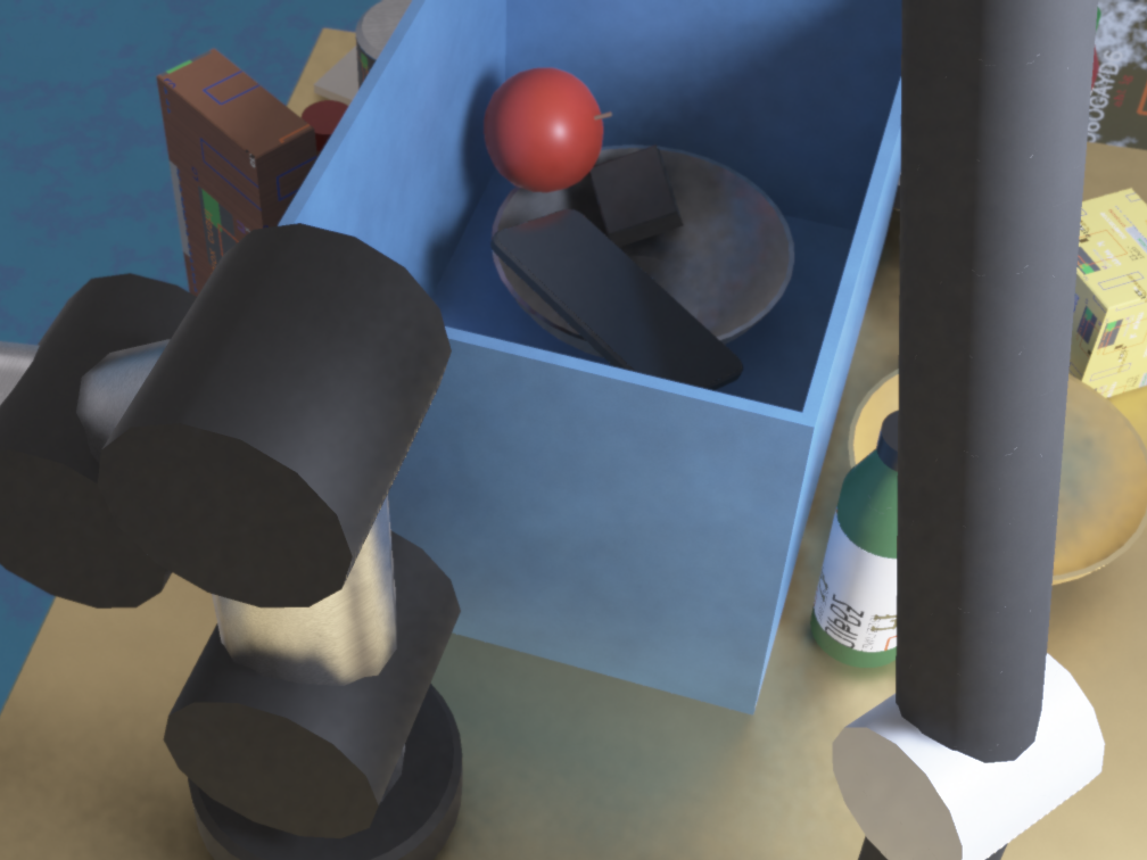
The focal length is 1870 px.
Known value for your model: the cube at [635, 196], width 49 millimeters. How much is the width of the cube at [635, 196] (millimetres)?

49 millimeters

